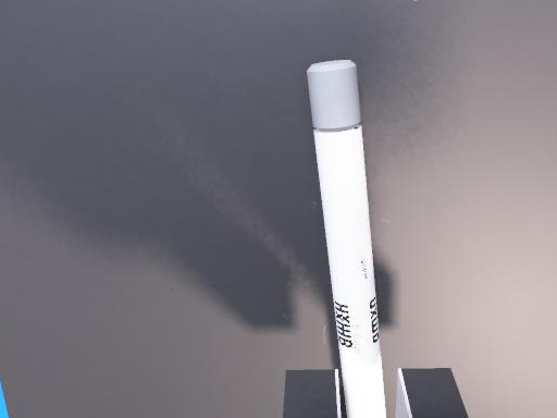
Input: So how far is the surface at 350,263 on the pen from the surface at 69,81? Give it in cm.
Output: 7
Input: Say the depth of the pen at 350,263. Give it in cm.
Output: 11.6
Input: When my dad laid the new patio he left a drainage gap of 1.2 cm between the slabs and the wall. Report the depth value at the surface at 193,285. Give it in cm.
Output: 13.1
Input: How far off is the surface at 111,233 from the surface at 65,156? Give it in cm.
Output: 2
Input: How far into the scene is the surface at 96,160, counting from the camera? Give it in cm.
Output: 12.2
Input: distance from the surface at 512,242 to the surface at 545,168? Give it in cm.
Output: 1.8
